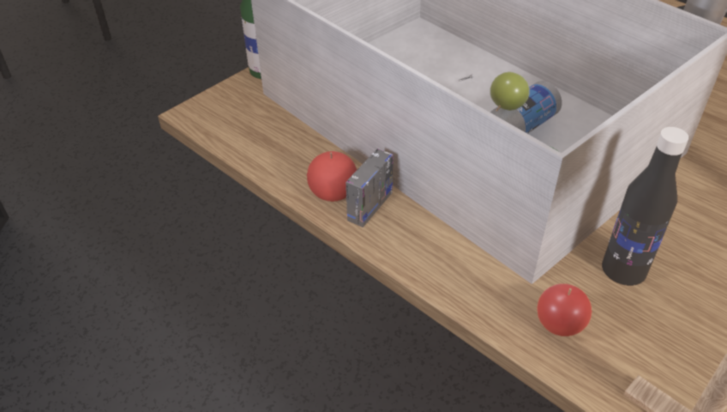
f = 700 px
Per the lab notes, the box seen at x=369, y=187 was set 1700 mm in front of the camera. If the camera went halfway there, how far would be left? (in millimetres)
850 mm
